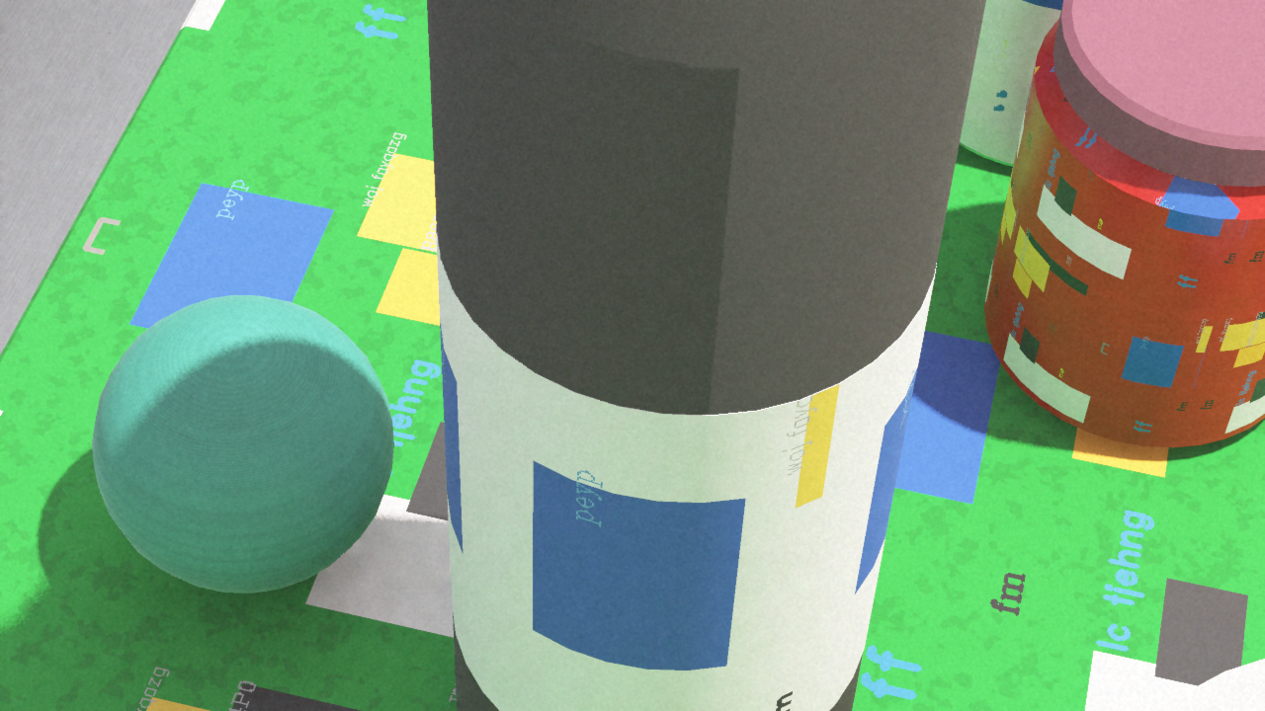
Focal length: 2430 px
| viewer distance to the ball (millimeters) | 511 |
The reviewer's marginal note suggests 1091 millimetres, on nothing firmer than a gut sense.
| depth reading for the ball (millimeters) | 511 |
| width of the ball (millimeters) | 65 |
